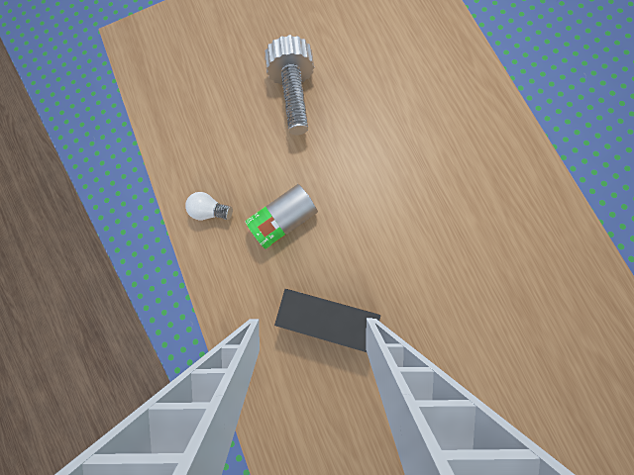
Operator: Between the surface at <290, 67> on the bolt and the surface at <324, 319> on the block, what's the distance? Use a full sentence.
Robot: Measured point to point, the surface at <290, 67> on the bolt and the surface at <324, 319> on the block are 0.24m apart.
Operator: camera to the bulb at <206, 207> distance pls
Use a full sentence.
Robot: The camera depth at the bulb at <206, 207> is 0.324m.
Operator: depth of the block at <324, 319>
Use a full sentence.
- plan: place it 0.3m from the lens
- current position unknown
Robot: Seen from the camera, the block at <324, 319> lies at a depth of 0.287m.
